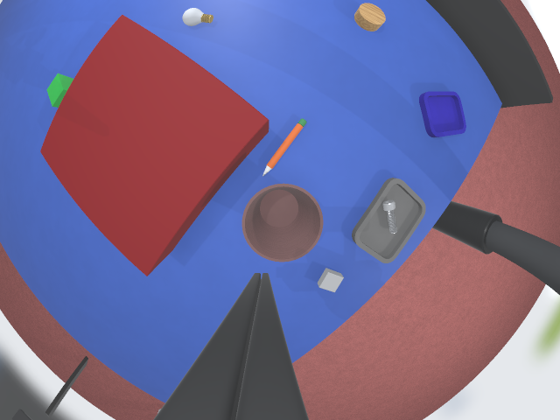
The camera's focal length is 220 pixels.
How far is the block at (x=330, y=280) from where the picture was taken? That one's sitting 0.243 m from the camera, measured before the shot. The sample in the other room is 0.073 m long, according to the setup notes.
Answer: 0.243 m, going by the figure you gave.
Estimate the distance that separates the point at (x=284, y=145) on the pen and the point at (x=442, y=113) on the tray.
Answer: Straight line: 0.216 m.
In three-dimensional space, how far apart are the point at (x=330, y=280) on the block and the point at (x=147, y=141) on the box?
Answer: It comes to 0.232 m.
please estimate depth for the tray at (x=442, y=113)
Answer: The depth is 0.216 m.
